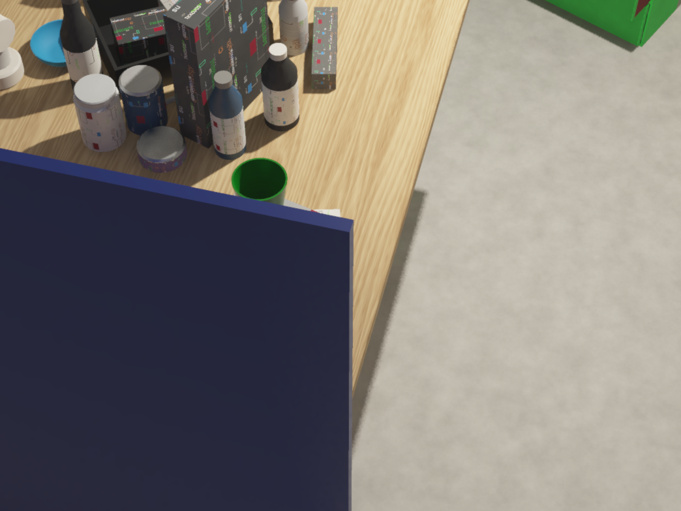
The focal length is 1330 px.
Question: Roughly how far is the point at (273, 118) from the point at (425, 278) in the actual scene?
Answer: 0.85 m.

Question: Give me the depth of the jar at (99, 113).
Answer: 2.25 m.

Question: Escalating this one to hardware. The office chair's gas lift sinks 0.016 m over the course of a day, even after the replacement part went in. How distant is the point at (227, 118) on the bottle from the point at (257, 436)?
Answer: 0.54 m.

